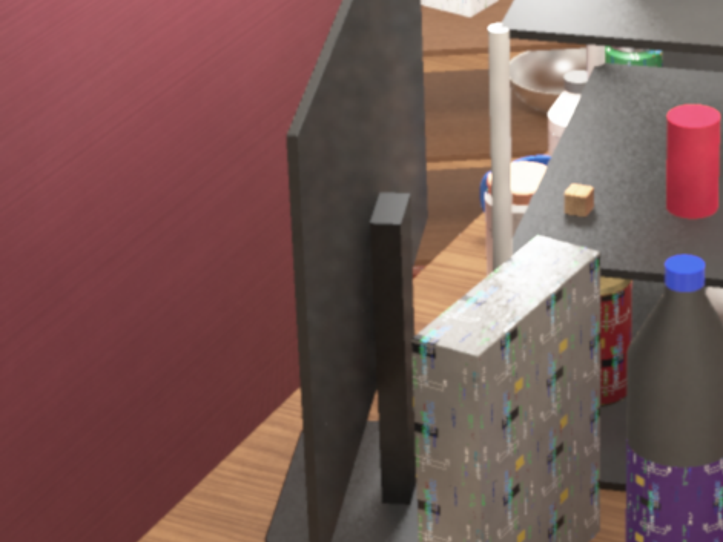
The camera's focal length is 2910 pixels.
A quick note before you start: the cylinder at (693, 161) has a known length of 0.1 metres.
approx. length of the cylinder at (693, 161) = 0.1 metres.
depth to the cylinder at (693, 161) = 2.6 metres.
